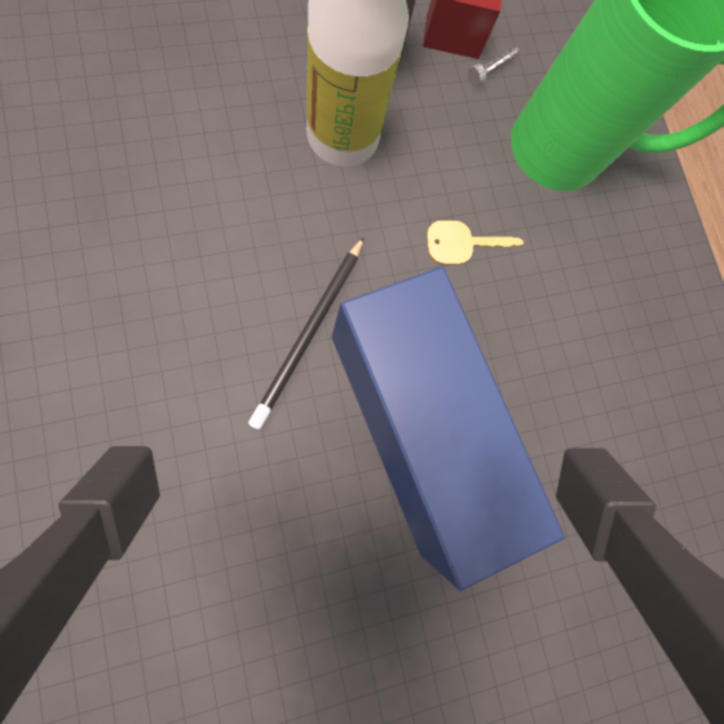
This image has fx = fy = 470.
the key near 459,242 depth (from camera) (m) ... 0.29
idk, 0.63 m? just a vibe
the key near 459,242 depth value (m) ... 0.29
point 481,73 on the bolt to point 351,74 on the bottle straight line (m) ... 0.13
